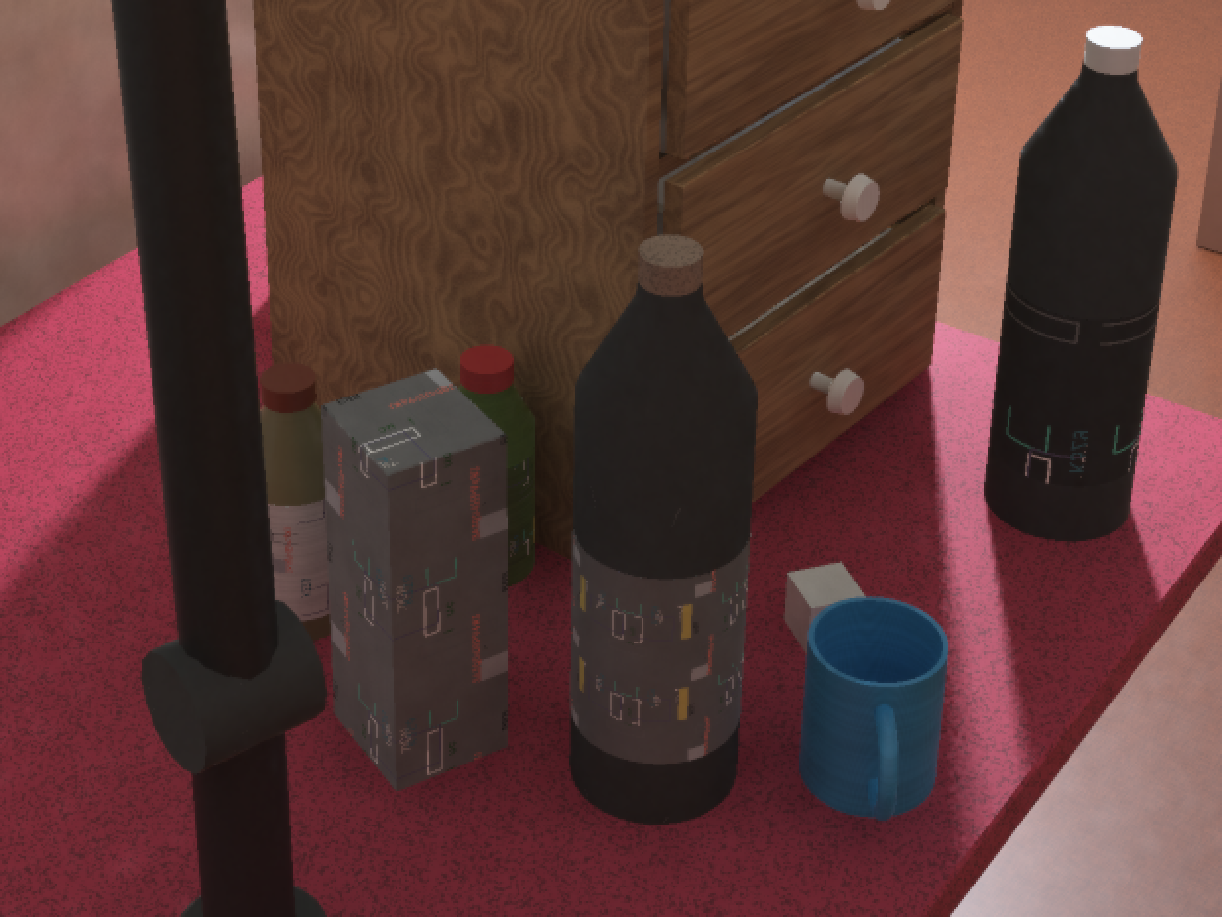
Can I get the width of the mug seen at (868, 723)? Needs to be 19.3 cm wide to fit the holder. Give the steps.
Distance from the camera ≈ 120.6 cm
Opposite edges: (803, 700), (942, 714)
Size in pixels = sqrt((942 - 803)^2 + (714 - 700)^2) = 140 px
Focal length ≈ 2400 px
Physical size = distance from the camera * size in pixels / focal length = 120.6 * 140 / 2400 = 7.0 cm
